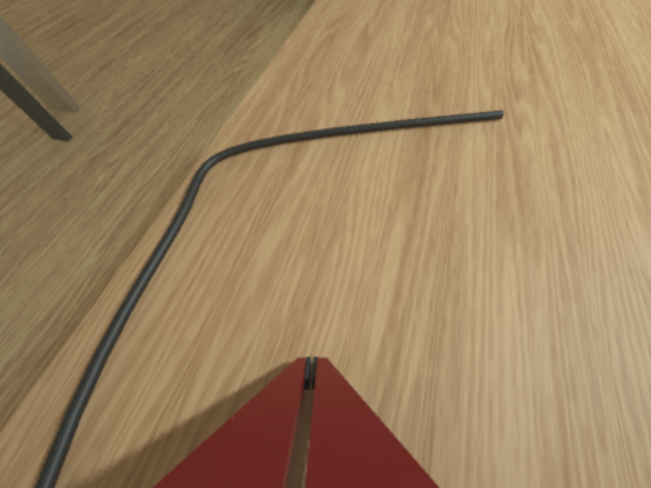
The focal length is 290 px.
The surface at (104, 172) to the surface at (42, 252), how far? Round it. 46 cm
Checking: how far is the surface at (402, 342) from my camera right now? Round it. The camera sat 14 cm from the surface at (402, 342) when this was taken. 14 cm
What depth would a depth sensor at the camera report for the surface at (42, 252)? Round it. 118 cm
